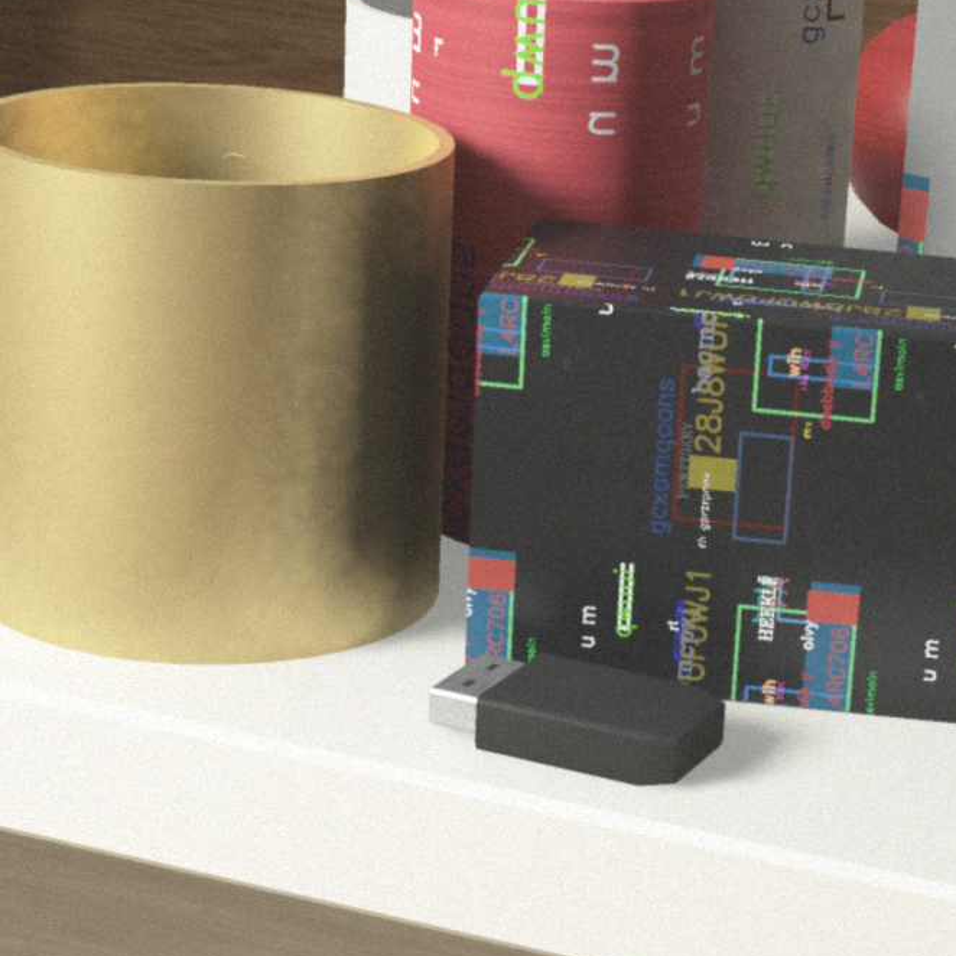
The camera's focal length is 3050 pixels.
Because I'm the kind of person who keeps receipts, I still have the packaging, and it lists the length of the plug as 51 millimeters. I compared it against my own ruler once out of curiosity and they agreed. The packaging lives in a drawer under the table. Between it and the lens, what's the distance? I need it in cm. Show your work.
True size = 5.1 cm (as stated)
Edge pixels: (435, 685), (718, 747)
Size in the image = sqrt((718 - 435)**2 + (747 - 685)**2) = 290 px
Distance from the camera = focal length * true size / size in the image = 3050 * 5.1 / 290 = 53.6 cm
